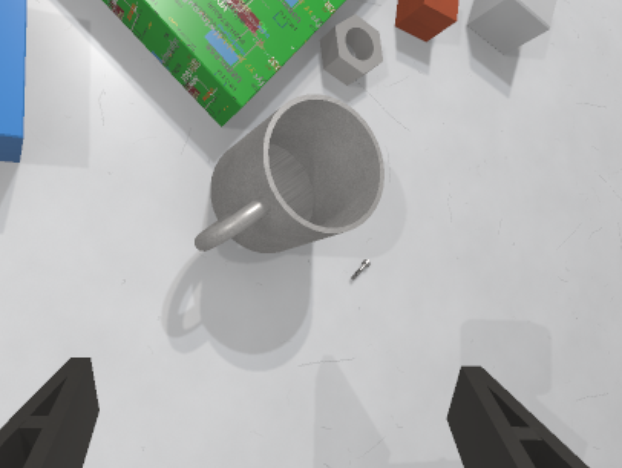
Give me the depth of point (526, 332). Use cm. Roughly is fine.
~47 cm
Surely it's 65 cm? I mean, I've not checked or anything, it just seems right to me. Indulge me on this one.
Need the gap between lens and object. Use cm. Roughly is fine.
~47 cm
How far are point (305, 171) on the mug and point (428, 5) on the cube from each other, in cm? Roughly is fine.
~16 cm
